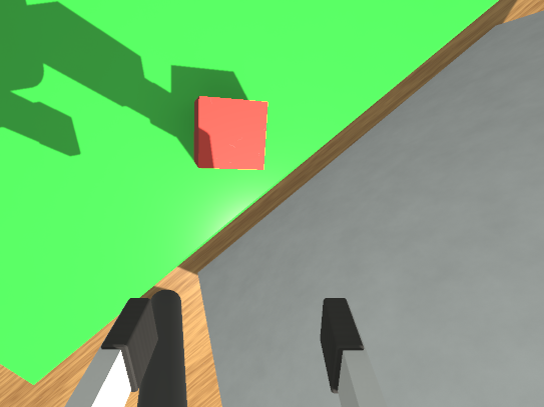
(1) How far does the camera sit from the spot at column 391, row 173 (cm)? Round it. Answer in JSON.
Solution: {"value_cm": 72}
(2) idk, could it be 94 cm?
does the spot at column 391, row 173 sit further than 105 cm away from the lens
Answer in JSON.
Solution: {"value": false}
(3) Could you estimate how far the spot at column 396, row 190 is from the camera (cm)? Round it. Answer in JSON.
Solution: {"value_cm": 65}
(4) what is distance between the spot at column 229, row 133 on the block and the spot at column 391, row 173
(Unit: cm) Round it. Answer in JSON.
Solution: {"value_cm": 60}
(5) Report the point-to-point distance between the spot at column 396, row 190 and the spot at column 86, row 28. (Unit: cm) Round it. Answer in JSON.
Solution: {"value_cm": 59}
